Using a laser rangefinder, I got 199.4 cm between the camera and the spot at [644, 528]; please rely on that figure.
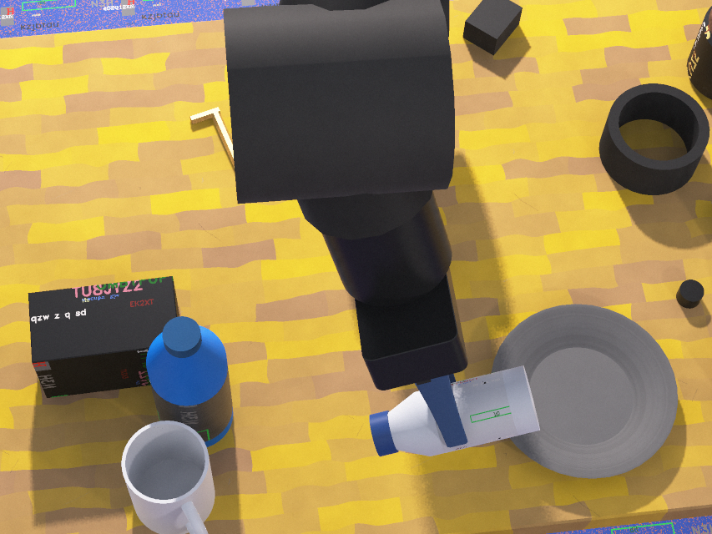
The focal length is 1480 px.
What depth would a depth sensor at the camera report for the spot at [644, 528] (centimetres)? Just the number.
199.4
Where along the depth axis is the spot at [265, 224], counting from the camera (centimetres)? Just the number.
139.5
